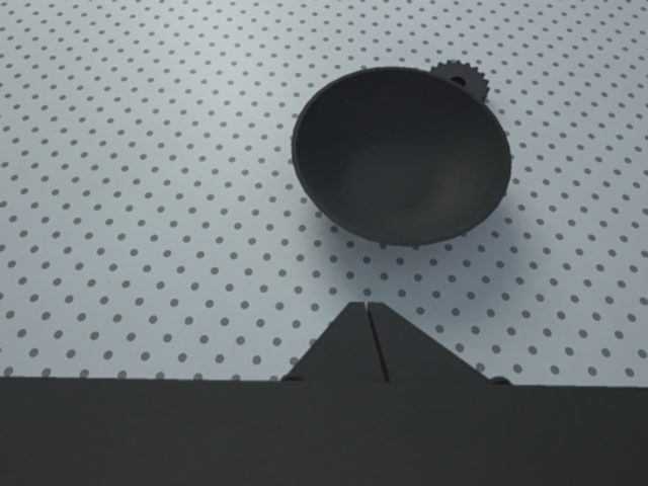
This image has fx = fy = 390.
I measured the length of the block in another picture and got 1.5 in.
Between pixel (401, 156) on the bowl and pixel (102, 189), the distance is 8.3 in.
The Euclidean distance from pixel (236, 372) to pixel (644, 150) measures 13 in.
